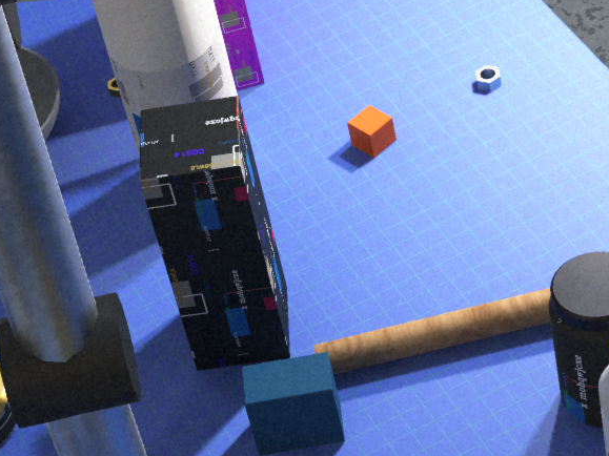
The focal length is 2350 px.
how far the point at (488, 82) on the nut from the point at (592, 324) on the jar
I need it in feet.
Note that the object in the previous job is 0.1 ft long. 1.3
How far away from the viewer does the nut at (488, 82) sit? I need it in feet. 6.2
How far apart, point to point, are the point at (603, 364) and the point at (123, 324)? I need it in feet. 1.1
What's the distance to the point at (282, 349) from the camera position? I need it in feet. 5.7
